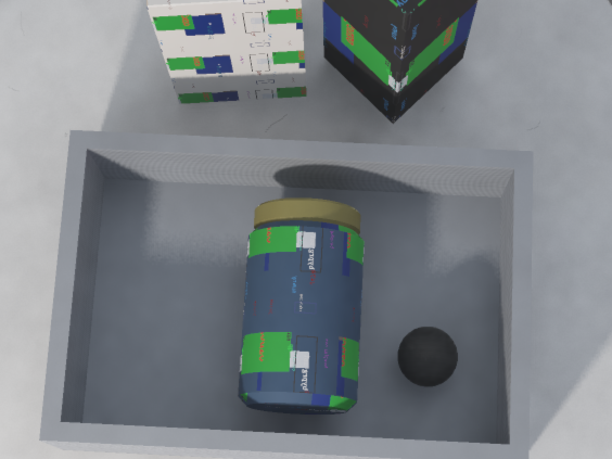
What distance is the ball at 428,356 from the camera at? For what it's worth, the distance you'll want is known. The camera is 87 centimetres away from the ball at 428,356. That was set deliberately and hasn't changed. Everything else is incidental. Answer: 87 centimetres.
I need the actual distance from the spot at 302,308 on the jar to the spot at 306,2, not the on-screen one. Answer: 25.2 centimetres.
